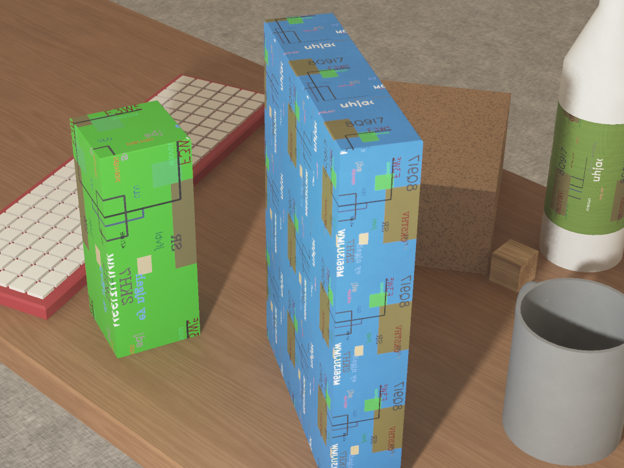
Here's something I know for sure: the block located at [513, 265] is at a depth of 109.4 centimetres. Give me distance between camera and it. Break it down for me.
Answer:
Depth ≈ 109.4 cm (as stated)
No estimate is needed, so the answer is 109.4 cm.
